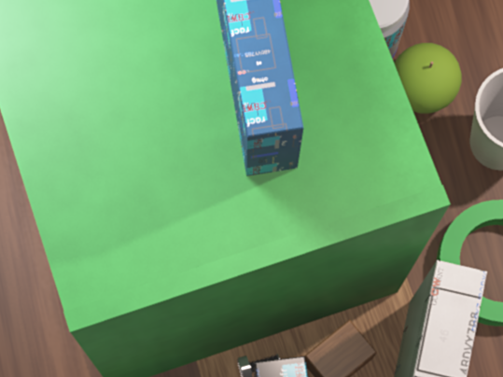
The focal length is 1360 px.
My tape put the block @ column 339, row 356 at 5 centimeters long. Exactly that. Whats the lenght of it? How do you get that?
True size = 5.0 cm, as given
Answer: 5.0 cm
